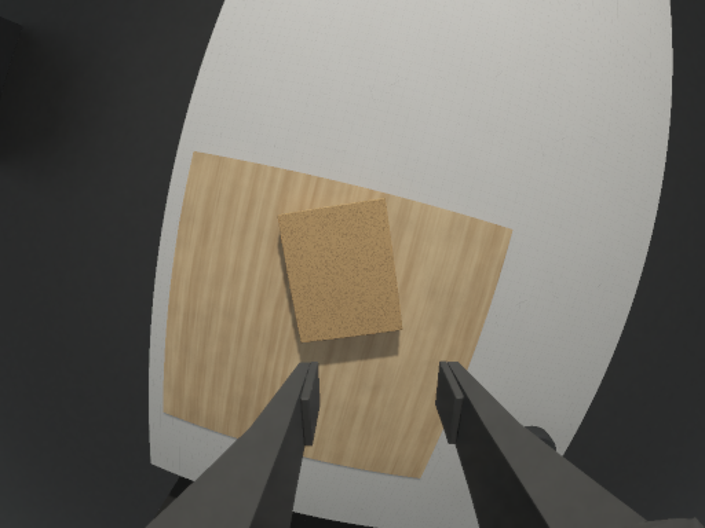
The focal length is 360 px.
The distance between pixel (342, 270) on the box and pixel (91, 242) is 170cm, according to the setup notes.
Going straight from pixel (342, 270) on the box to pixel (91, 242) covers 170cm.
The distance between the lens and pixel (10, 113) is 137.8cm.
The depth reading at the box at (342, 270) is 39.2cm.
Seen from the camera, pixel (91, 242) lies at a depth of 149.4cm.
